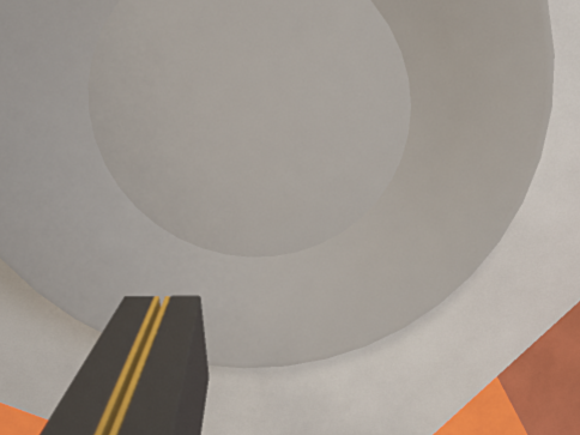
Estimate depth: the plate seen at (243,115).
18.5 centimeters
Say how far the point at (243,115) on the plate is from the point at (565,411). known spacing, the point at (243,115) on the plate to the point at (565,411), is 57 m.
I think there's been a mix-up: it looks like 57.3 centimeters, not 57 m.
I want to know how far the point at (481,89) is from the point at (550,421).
55 centimeters
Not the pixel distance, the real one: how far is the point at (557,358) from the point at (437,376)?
44.5 centimeters
